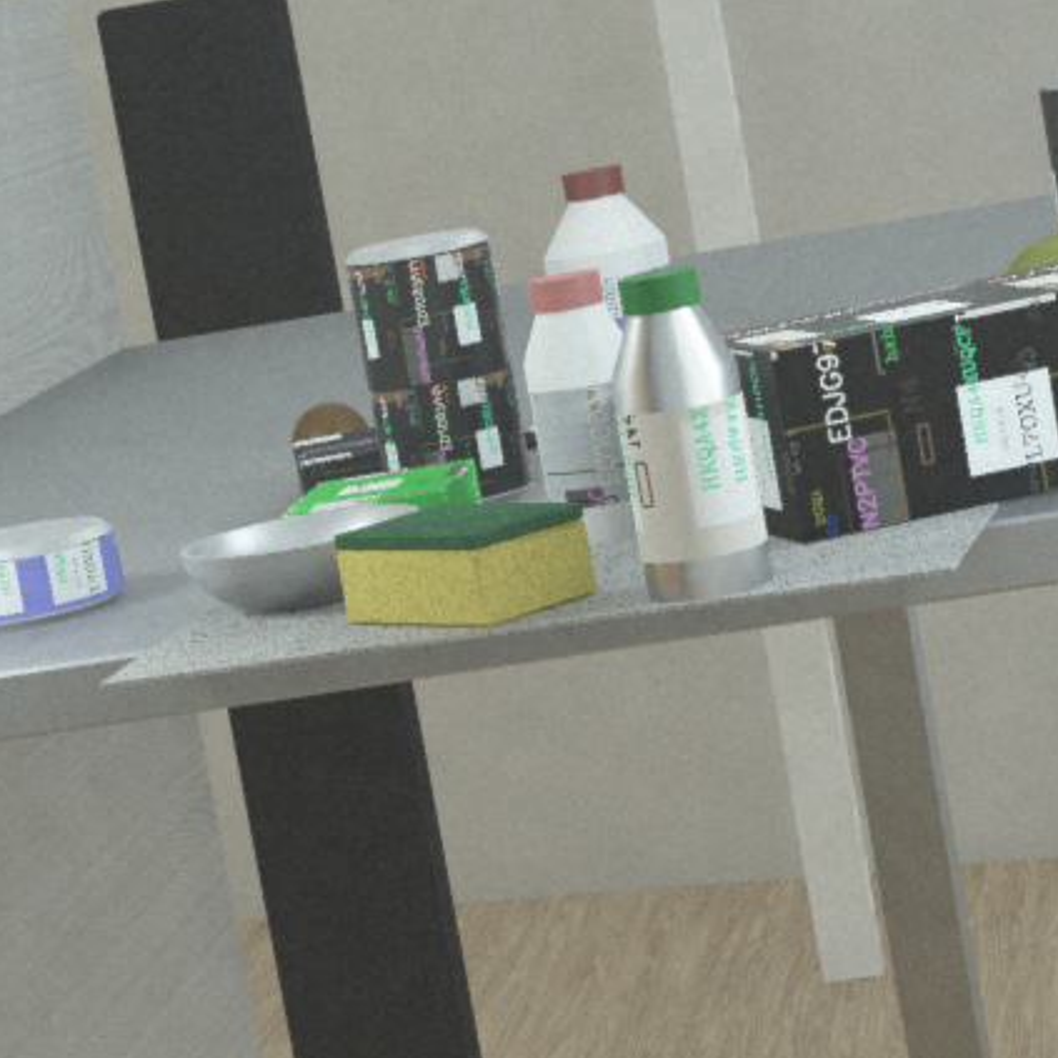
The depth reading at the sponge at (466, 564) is 1.64 meters.
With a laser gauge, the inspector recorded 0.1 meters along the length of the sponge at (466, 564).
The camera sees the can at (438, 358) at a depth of 1.94 meters.
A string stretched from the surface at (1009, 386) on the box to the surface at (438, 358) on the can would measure 0.32 meters.
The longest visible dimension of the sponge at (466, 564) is 0.1 meters.
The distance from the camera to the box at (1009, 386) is 1.7 meters.
